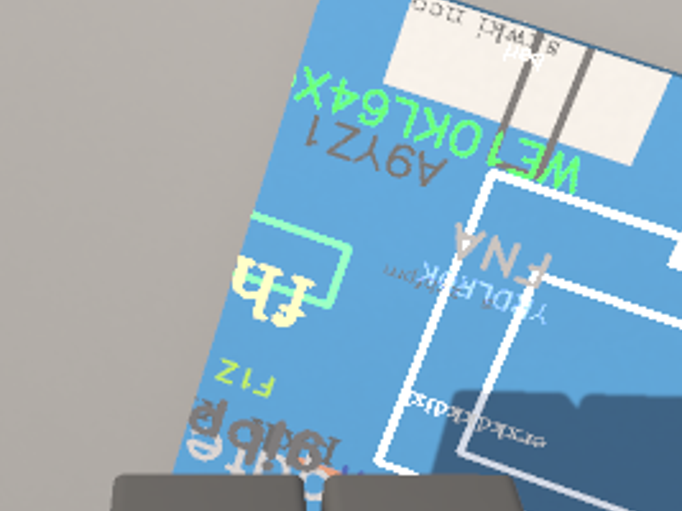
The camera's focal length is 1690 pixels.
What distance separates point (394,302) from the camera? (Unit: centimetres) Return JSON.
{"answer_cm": 13.1}

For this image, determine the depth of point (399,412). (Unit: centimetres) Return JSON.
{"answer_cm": 13.5}

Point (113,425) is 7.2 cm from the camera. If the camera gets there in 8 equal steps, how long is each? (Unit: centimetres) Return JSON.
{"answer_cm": 0.9}

